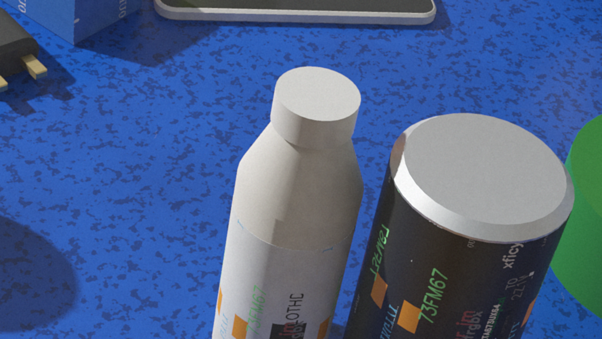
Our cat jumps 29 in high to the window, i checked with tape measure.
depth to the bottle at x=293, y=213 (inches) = 17.5
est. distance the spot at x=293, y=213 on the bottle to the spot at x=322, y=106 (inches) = 1.6
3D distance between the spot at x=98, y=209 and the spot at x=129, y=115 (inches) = 2.7
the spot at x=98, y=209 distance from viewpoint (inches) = 22.4
